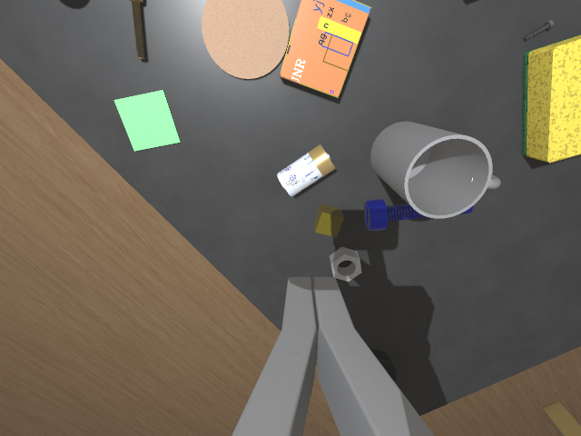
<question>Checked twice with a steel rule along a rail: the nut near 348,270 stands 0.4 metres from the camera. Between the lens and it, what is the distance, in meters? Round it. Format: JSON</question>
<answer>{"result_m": 0.4}</answer>
